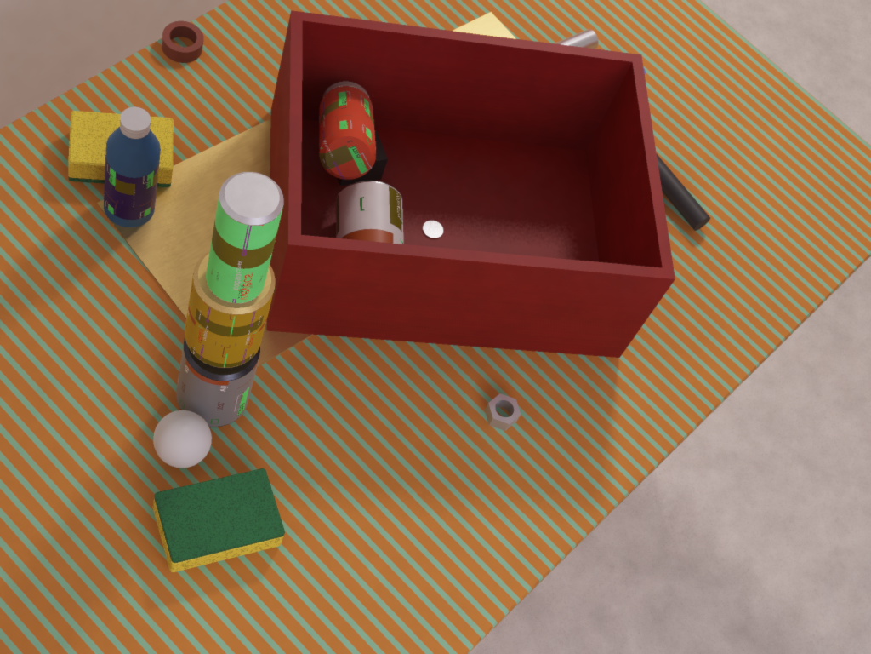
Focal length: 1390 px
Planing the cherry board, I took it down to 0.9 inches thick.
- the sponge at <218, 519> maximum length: 4.5 inches
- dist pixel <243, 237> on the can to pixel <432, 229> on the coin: 18.9 inches
